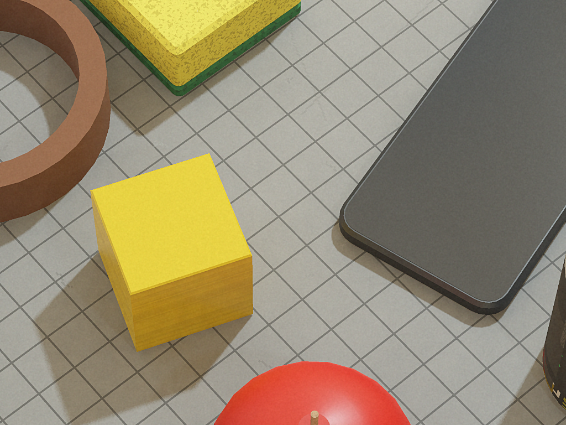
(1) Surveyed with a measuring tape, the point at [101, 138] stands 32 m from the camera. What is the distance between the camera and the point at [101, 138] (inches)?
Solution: I think there's been a mix-up: it looks like 32.3 inches, not 32 m.
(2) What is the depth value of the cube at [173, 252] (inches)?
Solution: 29.7 inches.
